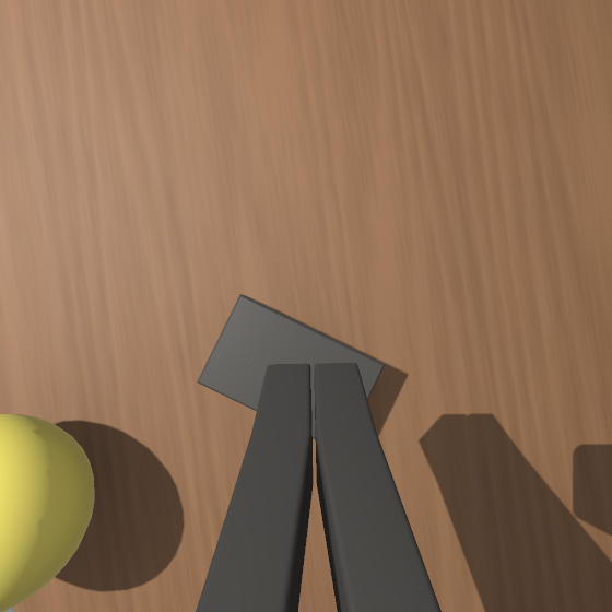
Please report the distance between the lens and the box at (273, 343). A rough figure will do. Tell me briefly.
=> I'd estimate 17 centimeters.
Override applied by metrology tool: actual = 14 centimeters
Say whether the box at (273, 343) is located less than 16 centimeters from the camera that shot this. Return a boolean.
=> True
